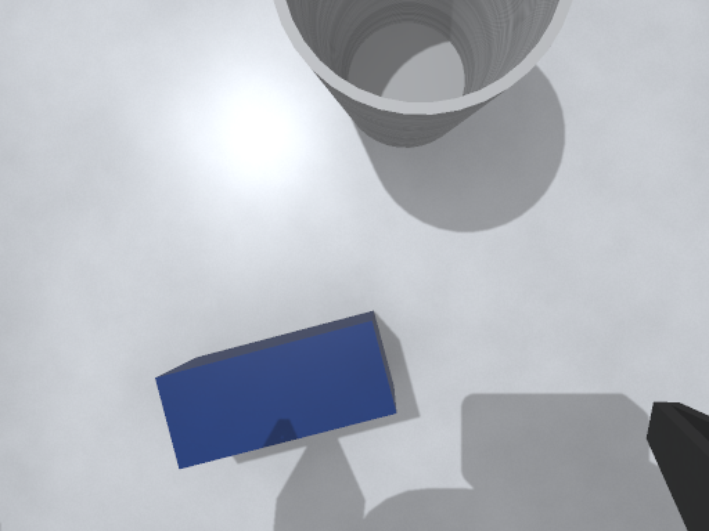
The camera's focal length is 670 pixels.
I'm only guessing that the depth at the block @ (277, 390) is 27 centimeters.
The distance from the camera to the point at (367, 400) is 23 centimeters.
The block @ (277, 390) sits 23 centimeters from the camera.
